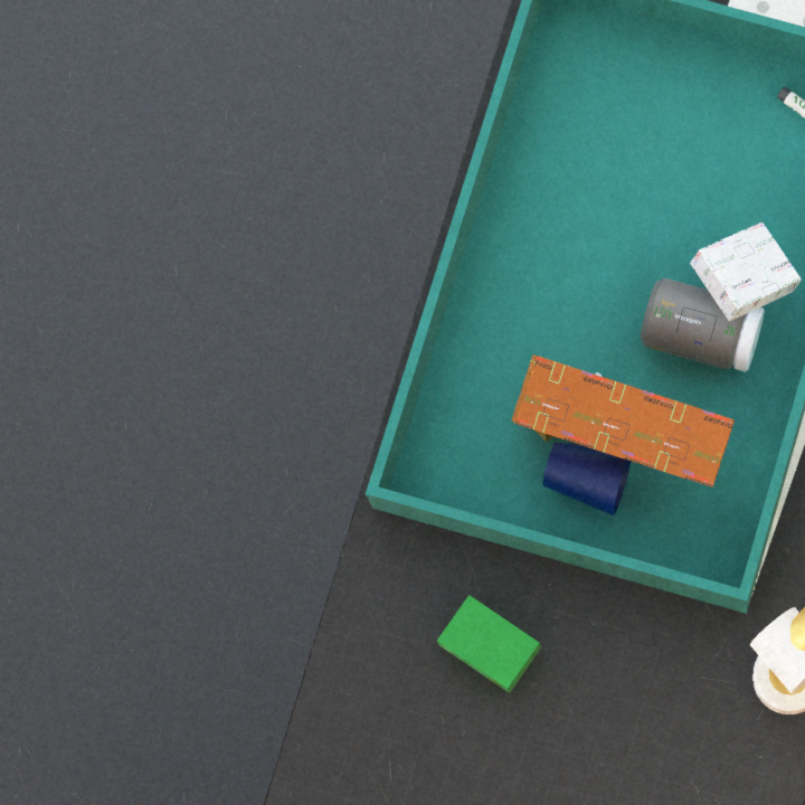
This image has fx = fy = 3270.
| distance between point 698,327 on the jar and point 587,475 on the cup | 0.19 m |
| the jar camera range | 3.33 m |
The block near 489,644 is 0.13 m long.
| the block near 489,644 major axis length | 0.13 m |
